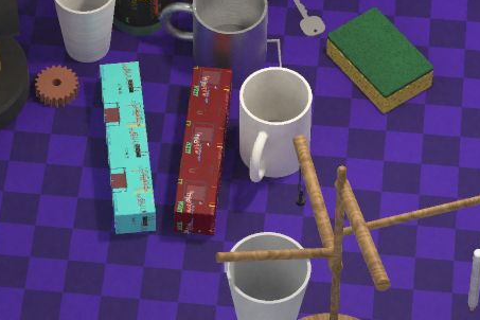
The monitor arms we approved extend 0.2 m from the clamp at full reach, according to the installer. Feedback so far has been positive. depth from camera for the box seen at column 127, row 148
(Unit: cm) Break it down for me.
Real size ~ 4.2 cm
Endpoints: (107, 149), (147, 145)
Size in the image = sqrt((147 - 107)**2 + (149 - 145)**2) = 40 px
Focal length ~ 2780 px
Distance from the camera = focal length * real size / size in the image = 2780 * 4.2 / 40 = 291.9 cm
